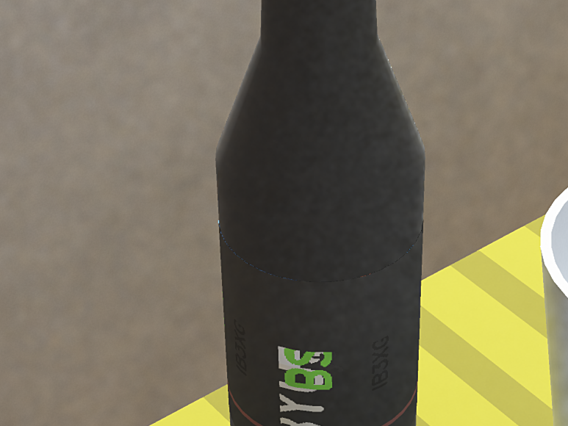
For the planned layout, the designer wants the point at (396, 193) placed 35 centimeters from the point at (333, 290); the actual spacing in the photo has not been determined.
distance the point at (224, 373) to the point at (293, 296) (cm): 55.3
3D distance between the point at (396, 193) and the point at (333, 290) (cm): 3.4
